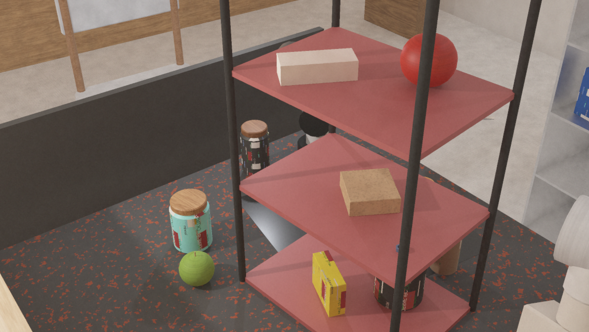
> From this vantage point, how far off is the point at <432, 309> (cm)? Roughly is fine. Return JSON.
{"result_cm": 117}
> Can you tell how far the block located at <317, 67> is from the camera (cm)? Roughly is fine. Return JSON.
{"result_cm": 94}
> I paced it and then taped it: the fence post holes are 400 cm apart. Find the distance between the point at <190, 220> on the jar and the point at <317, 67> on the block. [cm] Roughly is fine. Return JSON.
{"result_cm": 46}
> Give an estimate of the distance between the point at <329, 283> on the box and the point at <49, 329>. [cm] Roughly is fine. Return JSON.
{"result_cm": 50}
